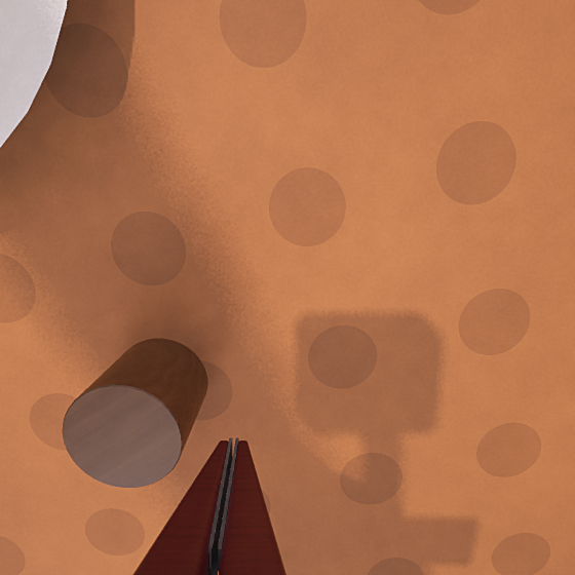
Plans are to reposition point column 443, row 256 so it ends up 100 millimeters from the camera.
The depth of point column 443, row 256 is 115 millimeters.
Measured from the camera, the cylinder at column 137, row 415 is 94 millimeters away.
